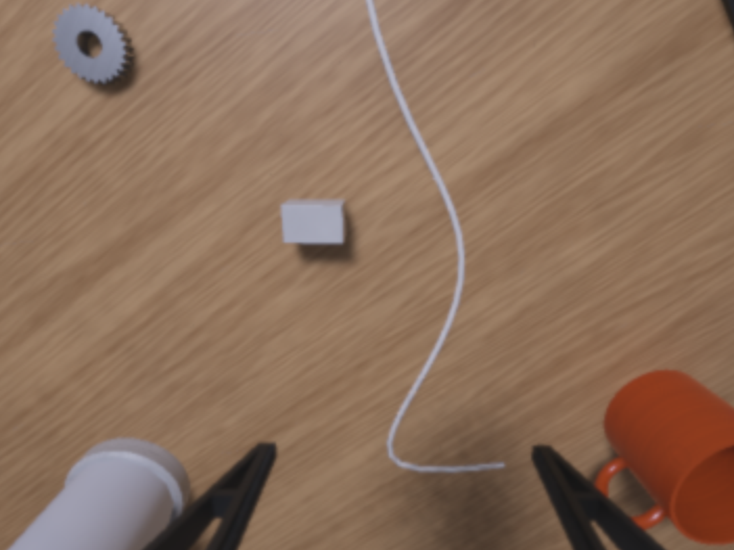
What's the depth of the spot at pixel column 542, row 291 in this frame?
In camera coordinates, the spot at pixel column 542, row 291 has a depth of 33.1 centimetres.

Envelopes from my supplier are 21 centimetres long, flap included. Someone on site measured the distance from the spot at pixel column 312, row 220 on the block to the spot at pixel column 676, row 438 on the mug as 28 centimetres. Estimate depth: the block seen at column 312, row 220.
The block seen at column 312, row 220 sits 28.8 centimetres from the camera.

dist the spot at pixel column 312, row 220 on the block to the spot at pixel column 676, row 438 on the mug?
A straight line from the spot at pixel column 312, row 220 on the block to the spot at pixel column 676, row 438 on the mug would be 28 centimetres long.

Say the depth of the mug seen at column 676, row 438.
Along the camera's viewing axis, the mug seen at column 676, row 438 is 28.1 centimetres out.

